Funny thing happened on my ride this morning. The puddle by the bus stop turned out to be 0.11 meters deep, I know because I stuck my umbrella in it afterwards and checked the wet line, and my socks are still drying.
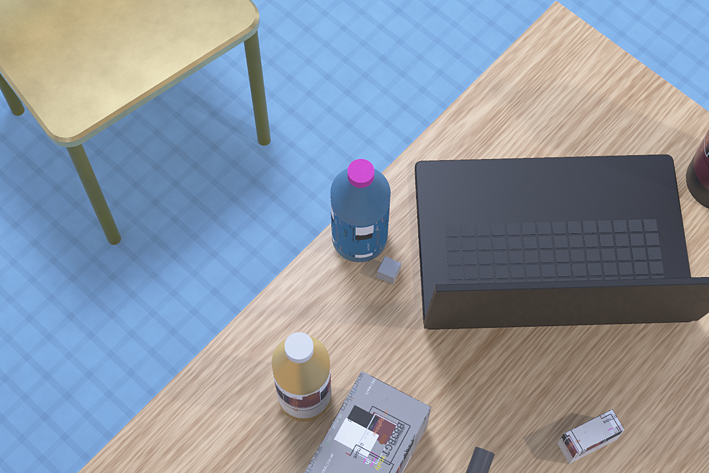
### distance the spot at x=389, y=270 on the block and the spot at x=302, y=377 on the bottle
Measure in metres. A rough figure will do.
0.2 meters

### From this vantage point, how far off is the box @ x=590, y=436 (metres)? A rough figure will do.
Around 1.4 meters.

